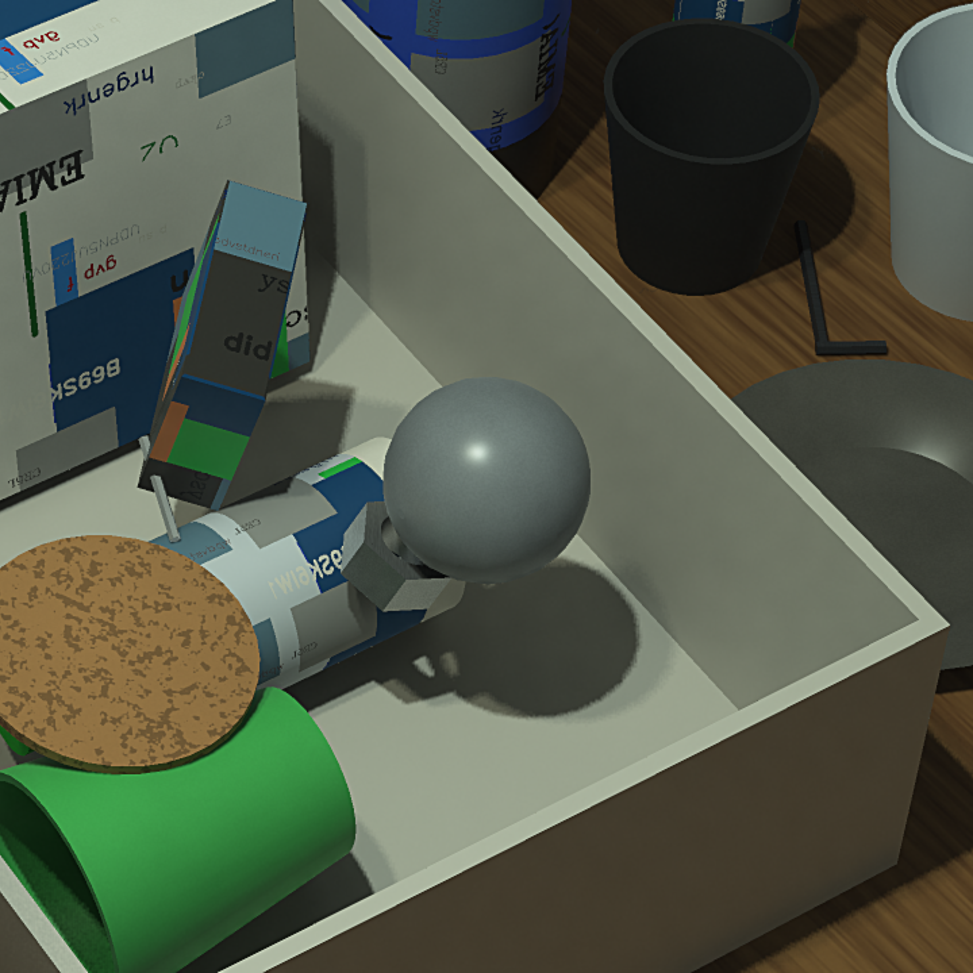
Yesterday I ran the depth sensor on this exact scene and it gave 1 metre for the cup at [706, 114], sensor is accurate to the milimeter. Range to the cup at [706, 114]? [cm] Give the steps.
Depth = 100.0 cm (from the question)
Answer: 100.0 cm
